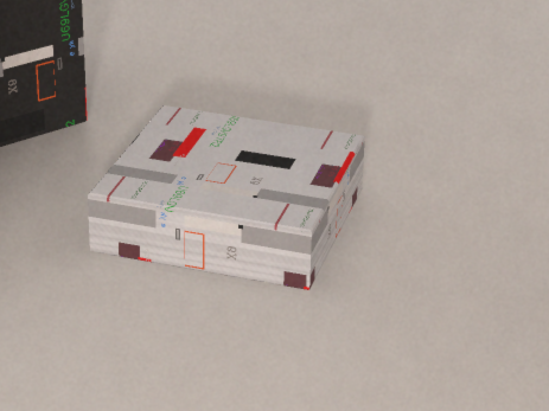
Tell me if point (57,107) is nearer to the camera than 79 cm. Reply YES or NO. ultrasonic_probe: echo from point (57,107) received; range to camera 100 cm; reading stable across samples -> NO.
